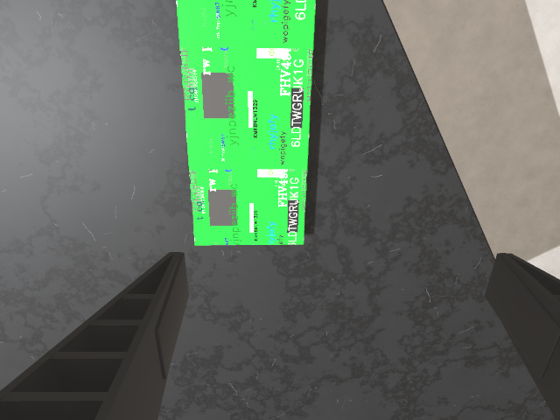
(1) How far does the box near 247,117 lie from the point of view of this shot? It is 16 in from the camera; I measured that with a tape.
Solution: It's 16 in away.
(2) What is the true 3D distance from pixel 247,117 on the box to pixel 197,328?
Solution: 11.1 in
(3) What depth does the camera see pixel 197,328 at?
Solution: Depth: 21.3 in.
